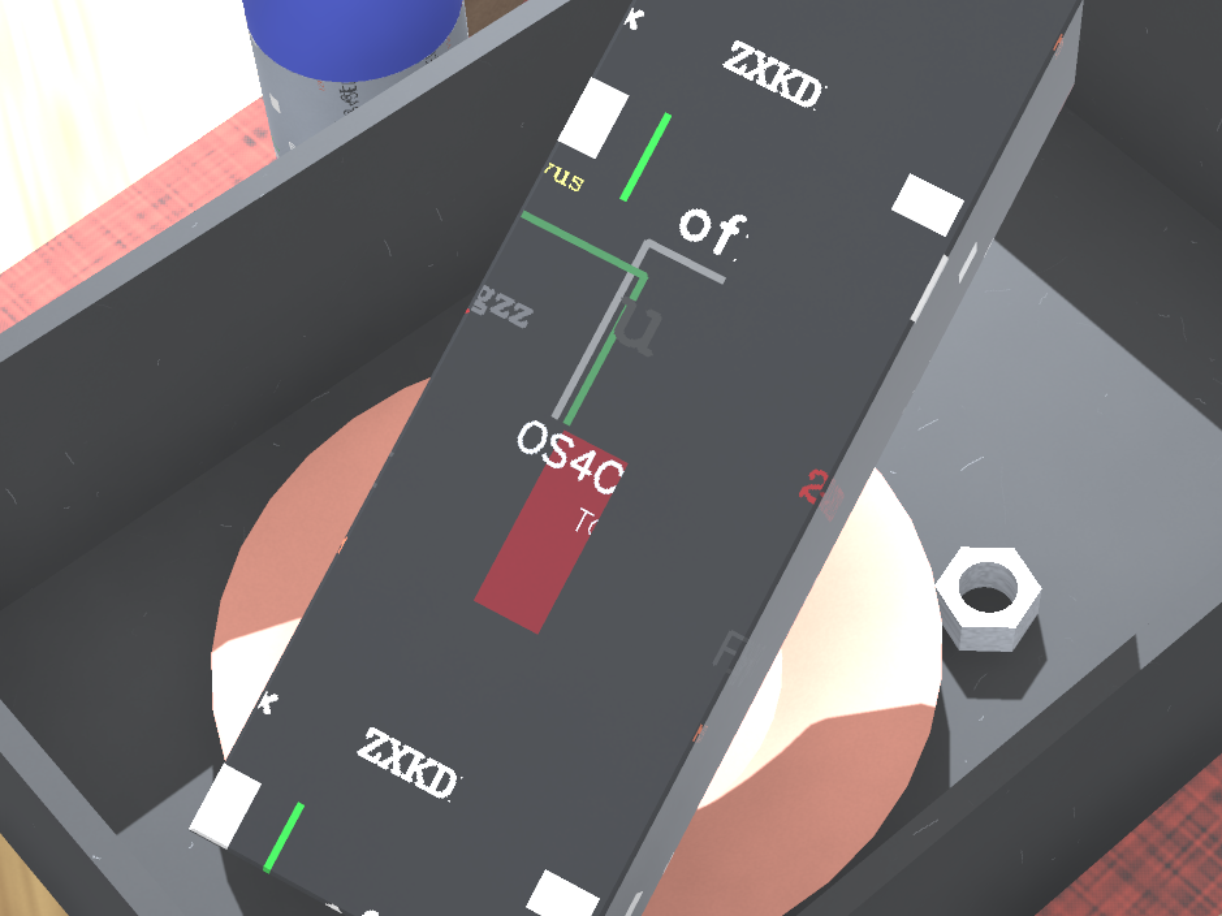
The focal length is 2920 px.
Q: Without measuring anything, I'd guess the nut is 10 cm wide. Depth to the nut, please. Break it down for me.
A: True size ≈ 2.1 cm
Endpoints: (937, 599), (1039, 599)
Apparent size = 1039 - 937 = 102 px
Distance = focal length × true size / apparent size = 2920 × 2.1 / 102 = 60.1 cm
